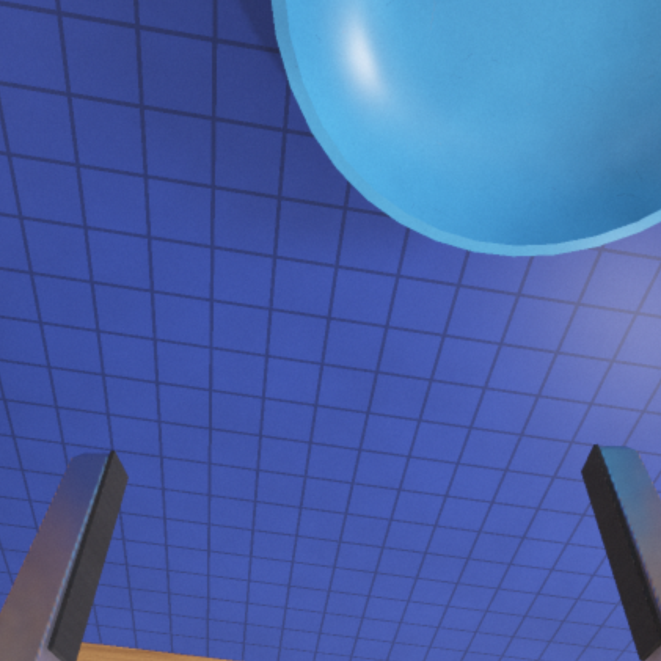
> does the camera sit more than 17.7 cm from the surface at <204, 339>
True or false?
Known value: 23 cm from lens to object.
True.
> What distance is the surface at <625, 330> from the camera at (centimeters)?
21.3 cm.
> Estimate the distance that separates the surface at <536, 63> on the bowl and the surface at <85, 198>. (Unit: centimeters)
14.3 cm.
